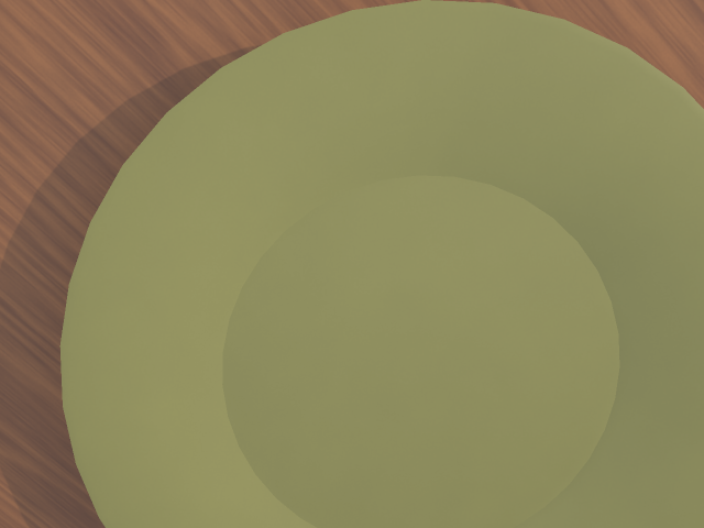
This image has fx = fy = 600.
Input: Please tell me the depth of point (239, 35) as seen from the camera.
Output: ~0.193 metres
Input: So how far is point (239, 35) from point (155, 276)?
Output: ~0.083 metres
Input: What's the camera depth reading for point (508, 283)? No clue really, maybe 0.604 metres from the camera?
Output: ~0.211 metres
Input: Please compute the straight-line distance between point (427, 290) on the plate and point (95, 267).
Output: ~0.11 metres
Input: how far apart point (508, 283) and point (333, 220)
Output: ~0.064 metres
